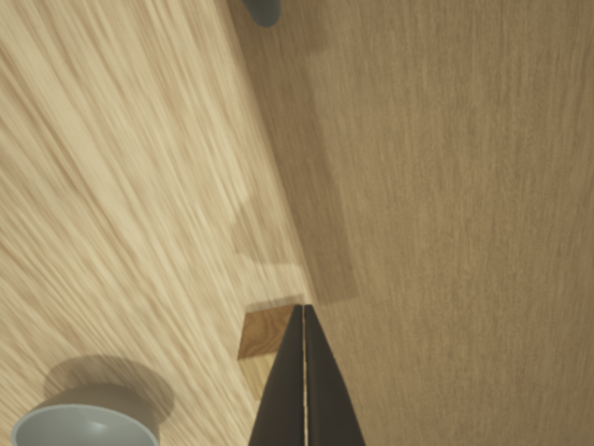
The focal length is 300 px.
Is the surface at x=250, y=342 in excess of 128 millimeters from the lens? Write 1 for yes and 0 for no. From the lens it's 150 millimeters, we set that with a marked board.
1
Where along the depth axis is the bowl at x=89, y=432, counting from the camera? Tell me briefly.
The bowl at x=89, y=432 has a depth from the camera of 202 millimeters.
